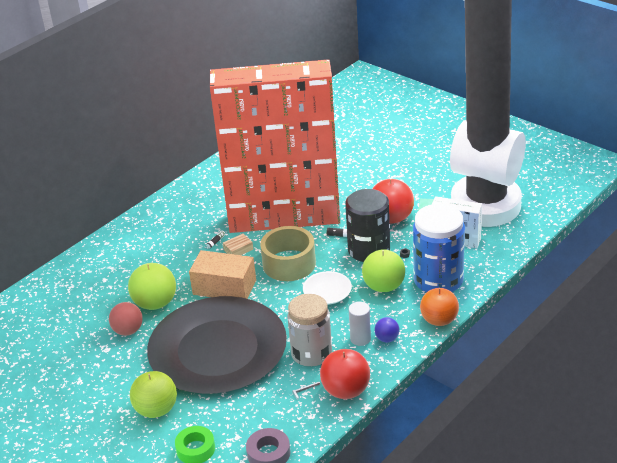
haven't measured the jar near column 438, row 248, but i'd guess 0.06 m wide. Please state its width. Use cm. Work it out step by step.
Depth: about 182.4 cm
Opposite edges: (413, 247), (464, 247)
Size in the image = 464 - 413 = 51 px
Focal length: about 1120 px
Physical size = depth * size in the image / focal length = 182.4 * 51 / 1120 = 8.3 cm
